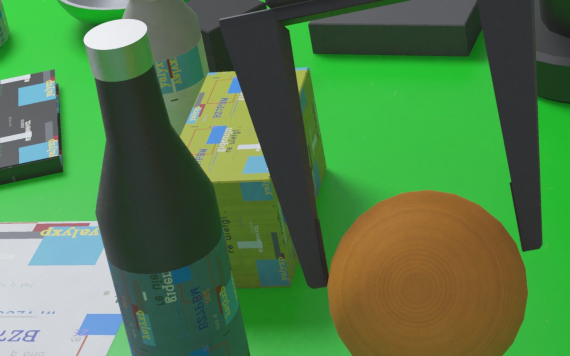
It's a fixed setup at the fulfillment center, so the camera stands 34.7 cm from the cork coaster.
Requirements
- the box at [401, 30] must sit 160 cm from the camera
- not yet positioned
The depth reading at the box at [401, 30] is 123.5 cm.
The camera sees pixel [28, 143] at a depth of 119.9 cm.
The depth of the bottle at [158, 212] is 83.8 cm.
